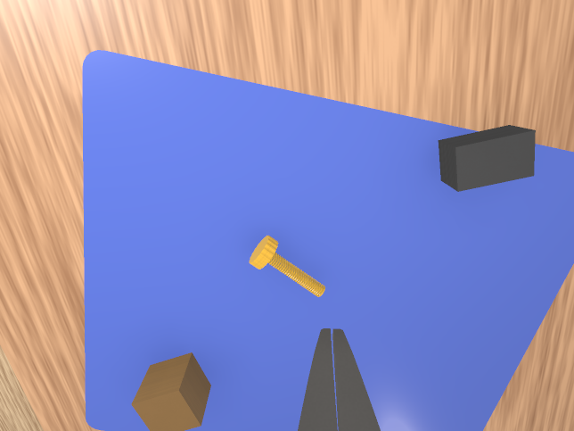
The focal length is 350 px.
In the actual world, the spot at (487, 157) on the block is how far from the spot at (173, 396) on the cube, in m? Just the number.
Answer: 0.219
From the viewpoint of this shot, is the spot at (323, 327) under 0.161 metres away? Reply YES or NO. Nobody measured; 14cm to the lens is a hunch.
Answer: NO
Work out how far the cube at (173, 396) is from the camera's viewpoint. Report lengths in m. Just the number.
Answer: 0.213
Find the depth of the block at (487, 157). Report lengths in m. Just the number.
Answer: 0.171
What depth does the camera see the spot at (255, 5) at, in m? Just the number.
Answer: 0.168
